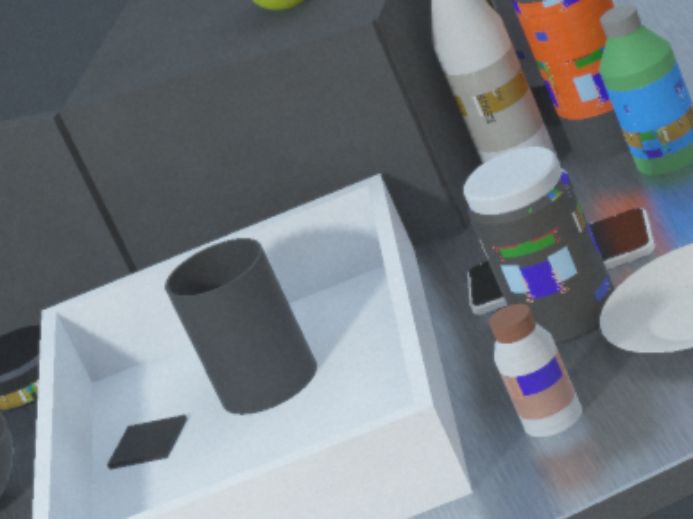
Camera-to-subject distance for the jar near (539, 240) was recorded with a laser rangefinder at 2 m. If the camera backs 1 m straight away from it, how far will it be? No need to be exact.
3 m.
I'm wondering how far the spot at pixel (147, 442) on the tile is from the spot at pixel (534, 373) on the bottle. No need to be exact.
Approx. 0.4 m.
